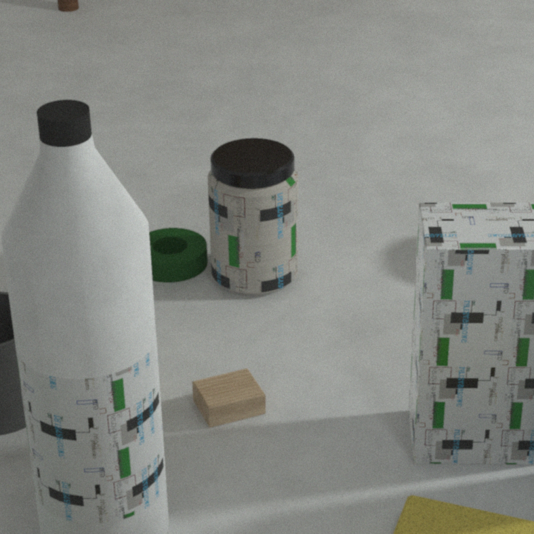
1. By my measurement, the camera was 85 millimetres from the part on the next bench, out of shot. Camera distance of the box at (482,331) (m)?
0.901 metres
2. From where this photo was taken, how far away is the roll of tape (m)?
1.191 metres
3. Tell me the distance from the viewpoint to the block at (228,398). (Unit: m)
1.003 metres
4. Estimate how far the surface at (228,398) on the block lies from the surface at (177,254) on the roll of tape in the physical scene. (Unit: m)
0.223 metres
